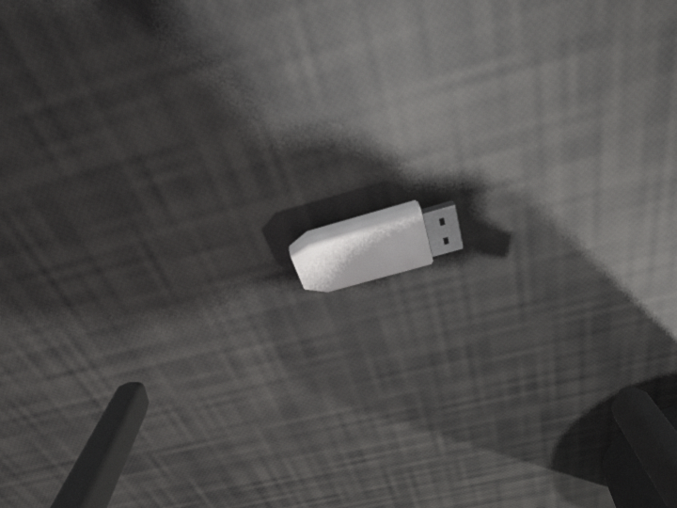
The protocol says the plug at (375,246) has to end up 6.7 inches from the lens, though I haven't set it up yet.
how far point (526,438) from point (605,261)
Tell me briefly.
Straight-line distance, point (526,438) to point (605,261): 3.2 inches.
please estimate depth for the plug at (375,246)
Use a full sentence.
Seen from the camera, the plug at (375,246) lies at a depth of 5 inches.
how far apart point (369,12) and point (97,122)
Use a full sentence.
Taking depth into account, point (369,12) and point (97,122) are 2.7 inches apart.
